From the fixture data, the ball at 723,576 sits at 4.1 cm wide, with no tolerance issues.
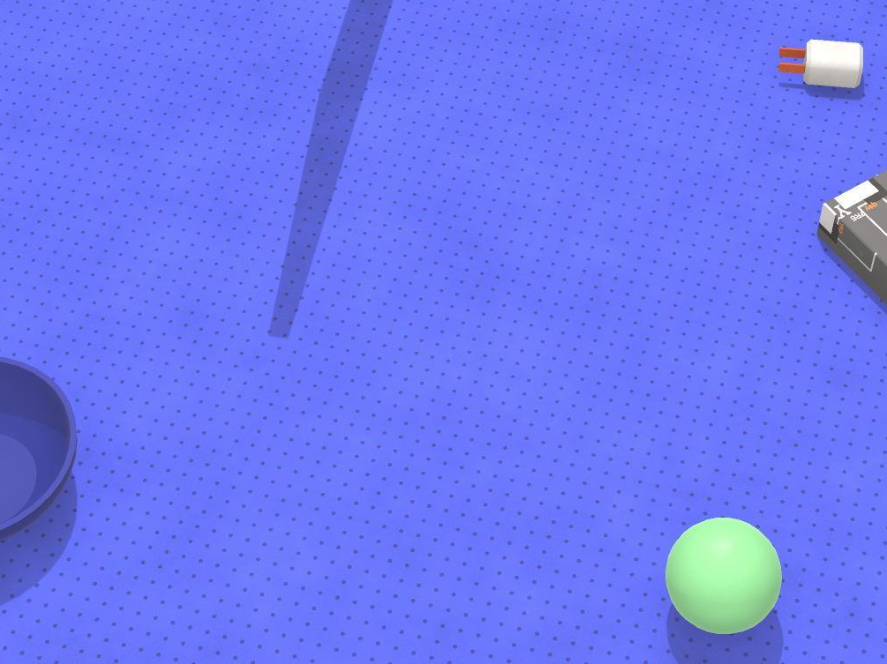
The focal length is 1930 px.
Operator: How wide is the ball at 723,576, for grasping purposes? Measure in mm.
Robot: 41 mm
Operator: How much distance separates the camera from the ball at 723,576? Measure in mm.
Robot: 678 mm
